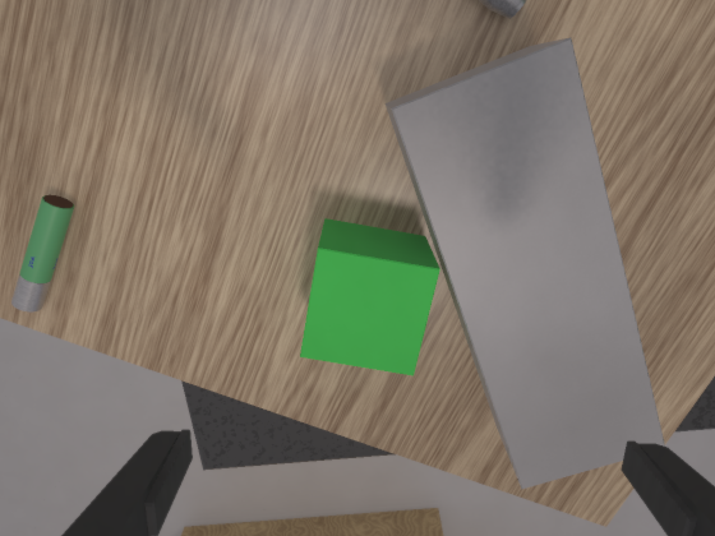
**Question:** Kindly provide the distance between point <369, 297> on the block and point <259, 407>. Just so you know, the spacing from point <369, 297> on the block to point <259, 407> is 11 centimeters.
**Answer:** 11 centimeters.

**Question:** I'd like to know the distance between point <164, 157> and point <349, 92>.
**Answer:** Approx. 8.5 centimeters.

